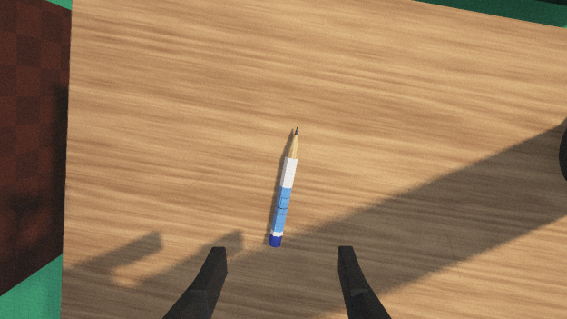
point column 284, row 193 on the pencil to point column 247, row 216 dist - 4.3 centimeters
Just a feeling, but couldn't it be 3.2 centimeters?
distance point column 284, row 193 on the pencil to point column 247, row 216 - 4.3 centimeters
